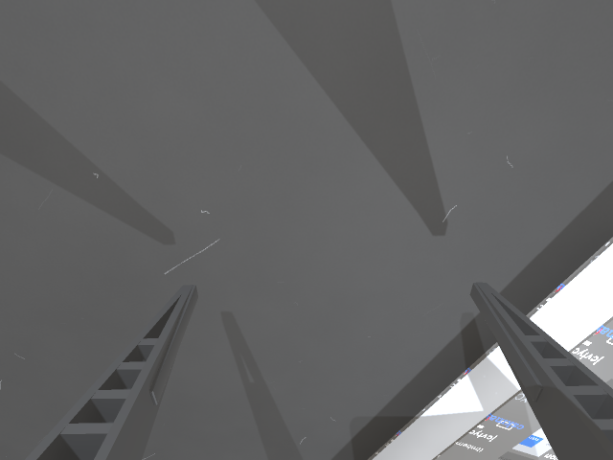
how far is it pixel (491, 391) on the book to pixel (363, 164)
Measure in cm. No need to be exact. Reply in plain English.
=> 13cm or so.
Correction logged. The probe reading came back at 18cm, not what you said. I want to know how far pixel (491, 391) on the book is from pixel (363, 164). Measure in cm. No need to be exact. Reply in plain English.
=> It's 18cm.
